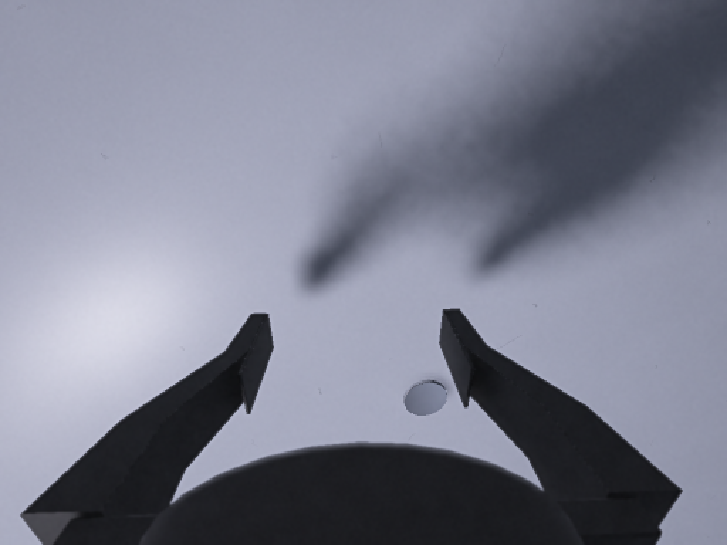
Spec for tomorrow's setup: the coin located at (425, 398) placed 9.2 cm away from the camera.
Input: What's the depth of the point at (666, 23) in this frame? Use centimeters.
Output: Roughly 10.7 cm from the viewpoint.
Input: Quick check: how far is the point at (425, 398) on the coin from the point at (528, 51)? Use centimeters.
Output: I'd say 15.2 cm.
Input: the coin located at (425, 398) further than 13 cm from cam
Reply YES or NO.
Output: YES
